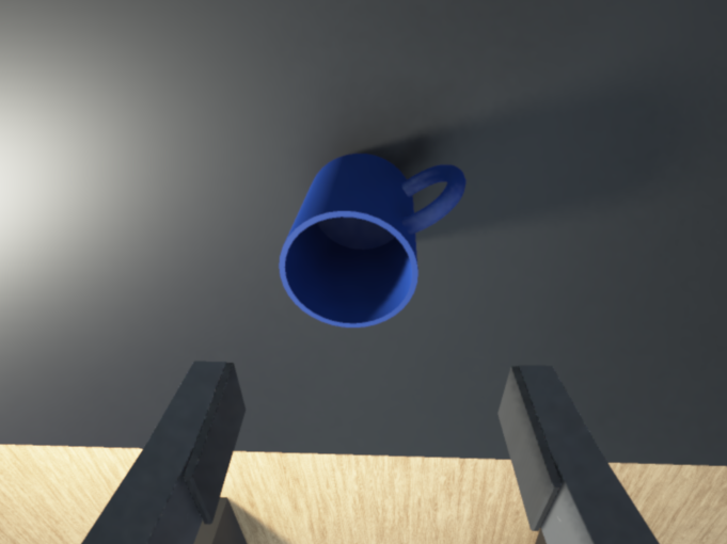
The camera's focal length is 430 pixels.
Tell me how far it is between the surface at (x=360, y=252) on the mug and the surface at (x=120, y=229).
roughly 18.5 centimeters
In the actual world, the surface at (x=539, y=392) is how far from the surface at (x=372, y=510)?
About 240.6 centimeters, straight-line.
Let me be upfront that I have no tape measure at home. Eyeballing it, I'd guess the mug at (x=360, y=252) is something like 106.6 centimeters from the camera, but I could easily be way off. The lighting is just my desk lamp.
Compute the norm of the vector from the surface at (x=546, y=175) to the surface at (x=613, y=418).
I get 26.3 centimeters.
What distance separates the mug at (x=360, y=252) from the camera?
31.1 centimeters or so.
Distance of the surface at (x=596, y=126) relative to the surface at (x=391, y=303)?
I get 16.6 centimeters.
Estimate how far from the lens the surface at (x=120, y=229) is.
About 32.5 centimeters from the camera.
